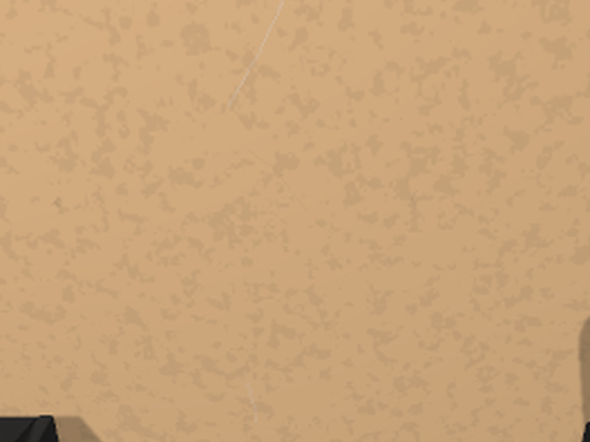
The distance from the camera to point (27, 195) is 8.6 cm.
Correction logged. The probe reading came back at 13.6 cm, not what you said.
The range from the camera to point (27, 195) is 13.6 cm.
